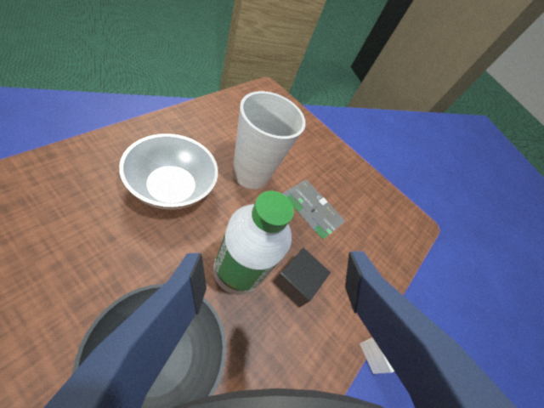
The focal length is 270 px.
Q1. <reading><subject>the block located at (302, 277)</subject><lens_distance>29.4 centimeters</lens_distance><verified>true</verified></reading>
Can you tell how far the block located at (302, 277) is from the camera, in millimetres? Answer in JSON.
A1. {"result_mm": 294}

